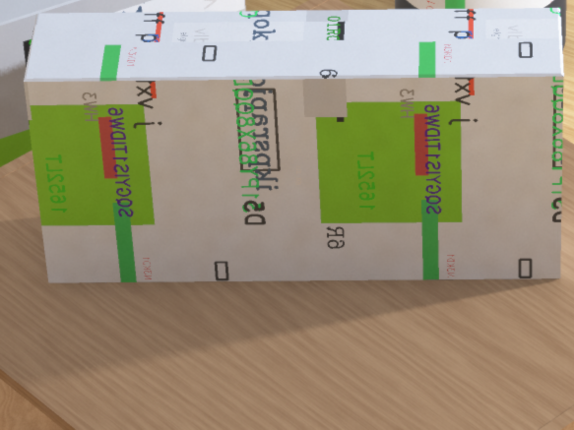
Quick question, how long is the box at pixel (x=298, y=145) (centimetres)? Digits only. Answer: 18.5
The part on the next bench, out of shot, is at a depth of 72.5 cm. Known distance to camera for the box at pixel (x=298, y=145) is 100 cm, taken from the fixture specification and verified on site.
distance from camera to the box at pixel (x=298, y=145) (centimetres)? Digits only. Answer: 100
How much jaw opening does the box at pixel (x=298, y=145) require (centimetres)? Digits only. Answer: 9.7
